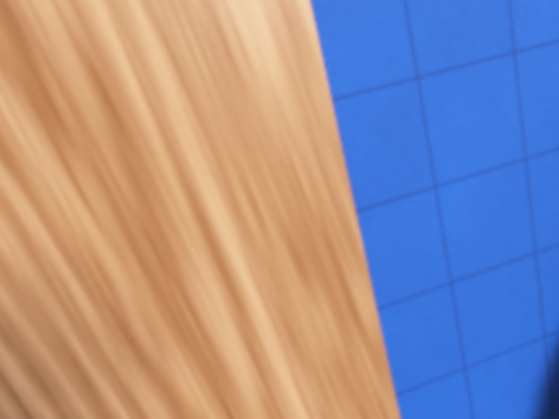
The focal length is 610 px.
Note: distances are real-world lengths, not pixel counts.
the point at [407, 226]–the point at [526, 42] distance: 6 cm.
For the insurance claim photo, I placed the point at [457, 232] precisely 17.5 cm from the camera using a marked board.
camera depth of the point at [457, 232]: 17.5 cm.
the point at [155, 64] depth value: 15 cm.
